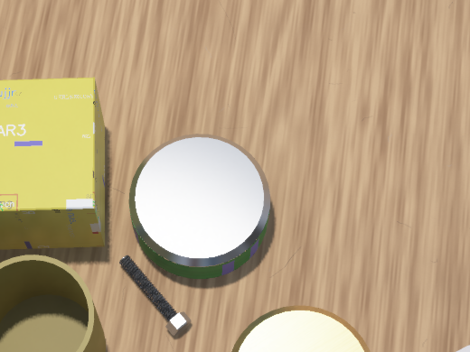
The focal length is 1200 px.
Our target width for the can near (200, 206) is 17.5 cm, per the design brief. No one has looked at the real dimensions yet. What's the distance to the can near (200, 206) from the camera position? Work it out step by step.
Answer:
Physical size: about 8.4 cm
Endpoints: (129, 206), (269, 206)
Size in pixels = 269 - 129 = 140 px
Depth = focal length * physical size / size in pixels = 1200 * 8.4 / 140 = 72.0 cm
